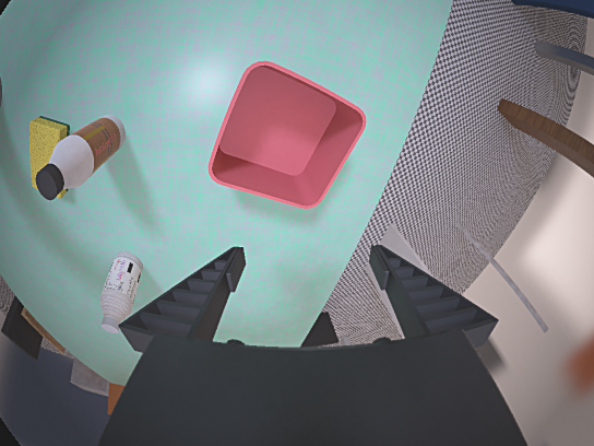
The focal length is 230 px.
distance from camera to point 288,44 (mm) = 209
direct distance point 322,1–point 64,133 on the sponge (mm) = 370
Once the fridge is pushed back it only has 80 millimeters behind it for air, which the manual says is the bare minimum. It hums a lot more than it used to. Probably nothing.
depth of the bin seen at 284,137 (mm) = 280
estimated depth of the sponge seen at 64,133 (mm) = 179
